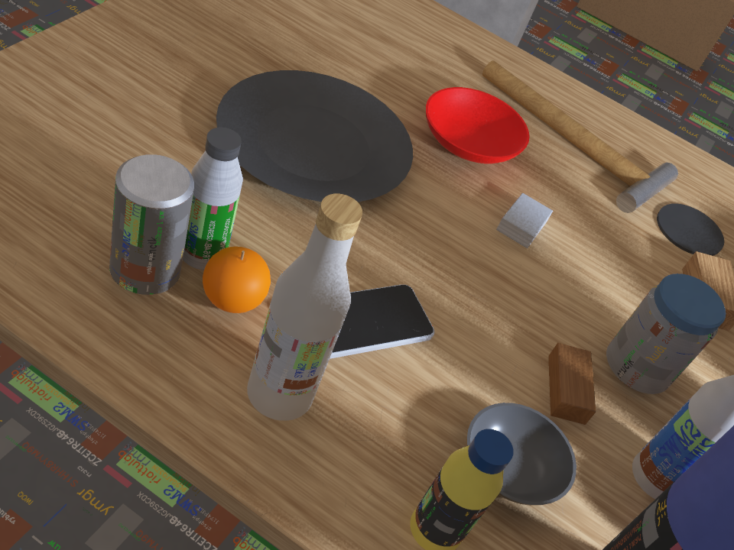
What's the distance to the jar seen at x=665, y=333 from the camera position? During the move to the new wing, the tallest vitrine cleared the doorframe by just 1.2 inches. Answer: 32.6 inches
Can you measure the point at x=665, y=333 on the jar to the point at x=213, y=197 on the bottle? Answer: 17.2 inches
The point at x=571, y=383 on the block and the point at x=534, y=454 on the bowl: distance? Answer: 3.3 inches
